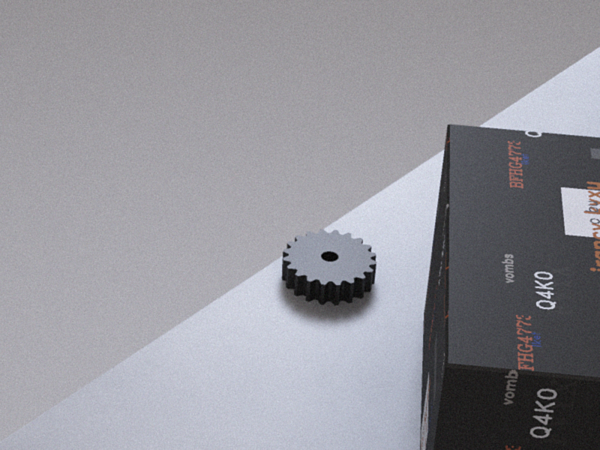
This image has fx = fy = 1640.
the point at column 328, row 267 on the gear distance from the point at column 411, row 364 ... 0.05 m.
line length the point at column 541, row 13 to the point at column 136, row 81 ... 0.677 m.
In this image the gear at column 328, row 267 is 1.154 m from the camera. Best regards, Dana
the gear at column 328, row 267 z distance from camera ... 1.154 m.
